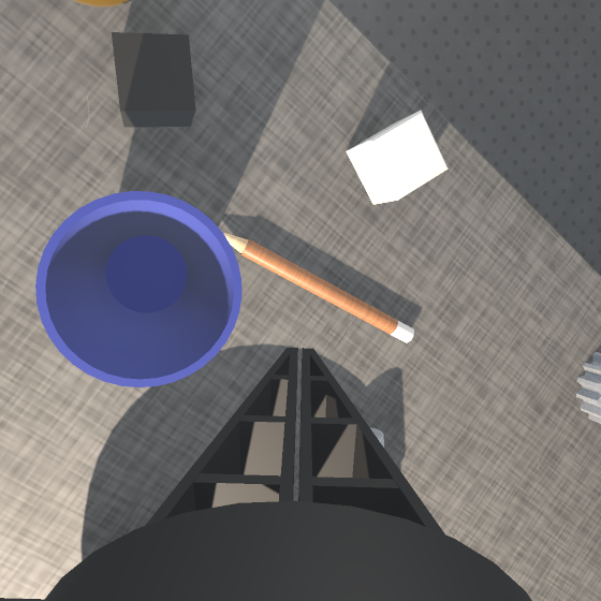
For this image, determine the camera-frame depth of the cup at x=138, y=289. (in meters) 0.279 meters
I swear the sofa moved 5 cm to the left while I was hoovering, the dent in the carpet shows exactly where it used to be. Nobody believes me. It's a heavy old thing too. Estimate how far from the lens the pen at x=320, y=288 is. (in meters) 0.301 meters
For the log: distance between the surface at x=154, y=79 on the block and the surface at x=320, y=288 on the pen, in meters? 0.139 meters
